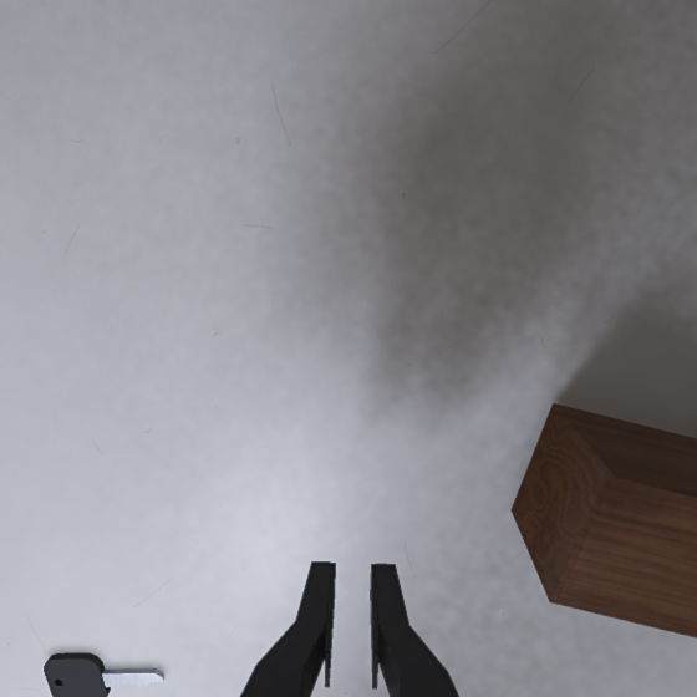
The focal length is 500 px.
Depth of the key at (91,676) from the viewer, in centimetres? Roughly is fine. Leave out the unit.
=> 22
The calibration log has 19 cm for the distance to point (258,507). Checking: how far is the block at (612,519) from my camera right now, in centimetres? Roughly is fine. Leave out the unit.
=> 13
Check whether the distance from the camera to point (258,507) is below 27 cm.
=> Yes.
